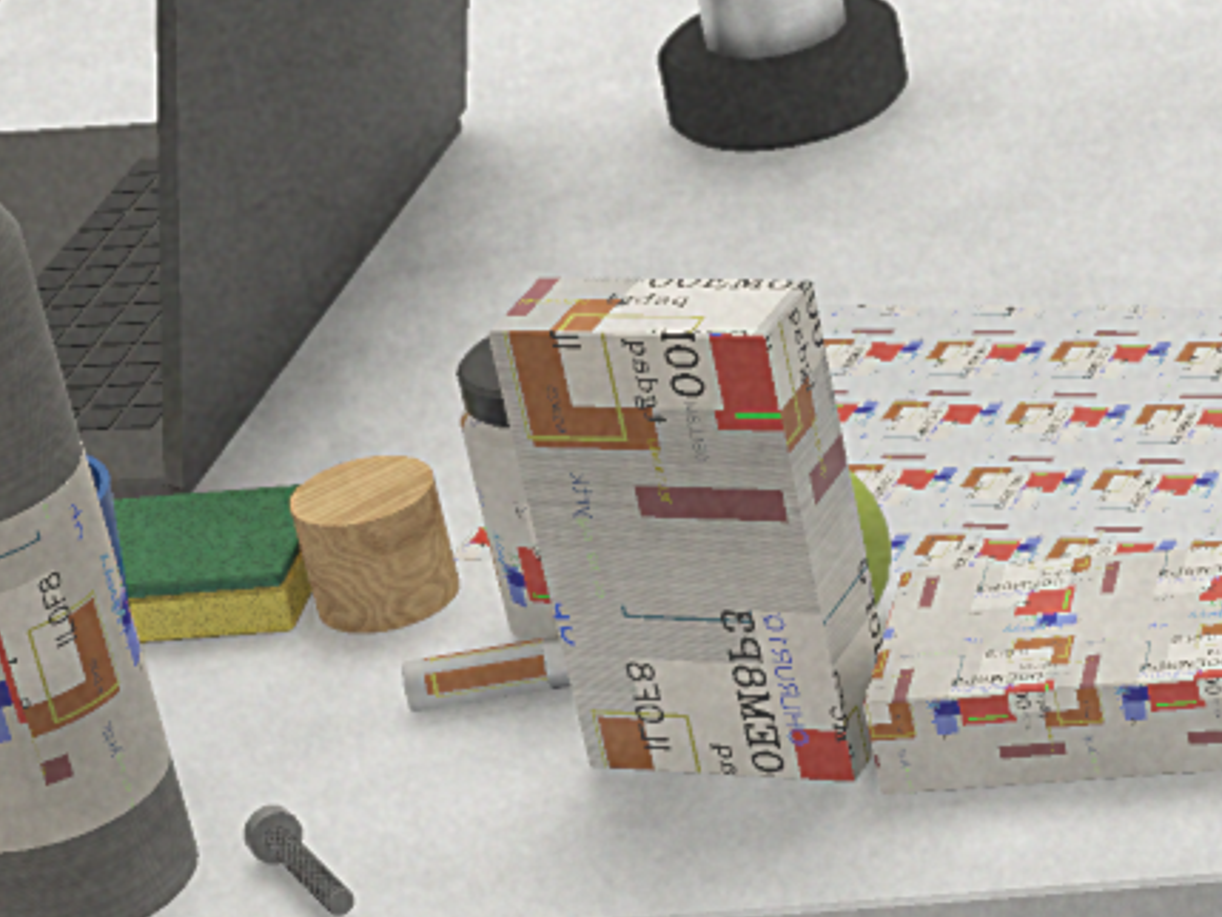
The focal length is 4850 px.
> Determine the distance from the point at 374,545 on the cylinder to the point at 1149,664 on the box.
approx. 0.32m
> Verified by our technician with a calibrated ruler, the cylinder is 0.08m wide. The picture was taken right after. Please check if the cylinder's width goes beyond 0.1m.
no
